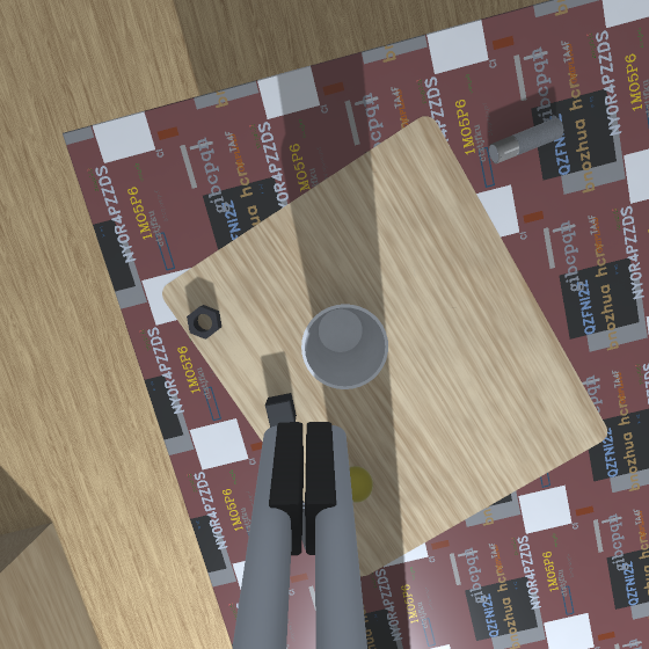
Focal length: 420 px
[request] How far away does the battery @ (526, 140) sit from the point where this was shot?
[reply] 427 mm
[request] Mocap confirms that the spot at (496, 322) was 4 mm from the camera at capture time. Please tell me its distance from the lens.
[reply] Roughly 477 mm. The 4 mm figure must have the wrong number or unit.
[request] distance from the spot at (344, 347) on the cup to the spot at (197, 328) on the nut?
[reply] 166 mm
